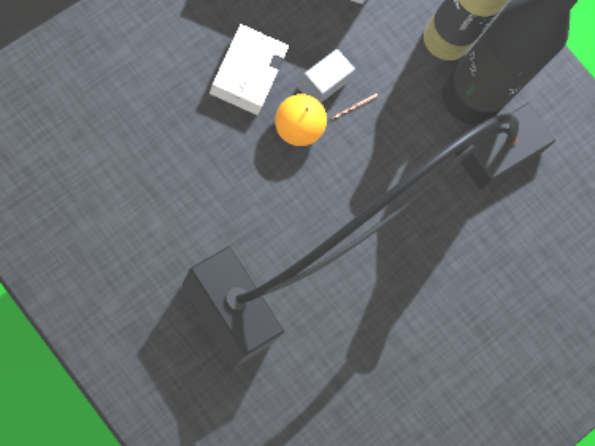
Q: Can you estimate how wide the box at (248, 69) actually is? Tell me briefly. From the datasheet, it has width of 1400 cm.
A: That 1400 cm doesn't fit this picture. I'd estimate 6 cm.
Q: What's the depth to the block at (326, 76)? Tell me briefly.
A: It's roughly 129 cm from the lens.
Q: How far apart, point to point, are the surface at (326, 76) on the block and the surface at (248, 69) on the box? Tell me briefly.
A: ~9.2 cm
